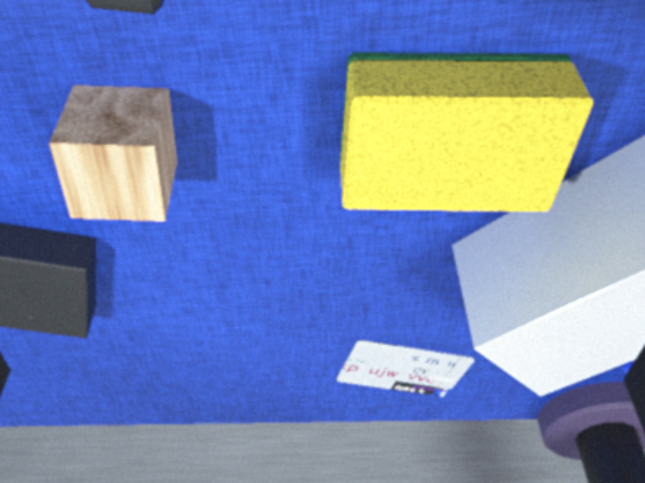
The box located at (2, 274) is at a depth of 35.8 cm.
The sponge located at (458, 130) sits 28.1 cm from the camera.
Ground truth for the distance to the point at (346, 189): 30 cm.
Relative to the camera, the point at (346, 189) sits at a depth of 30 cm.
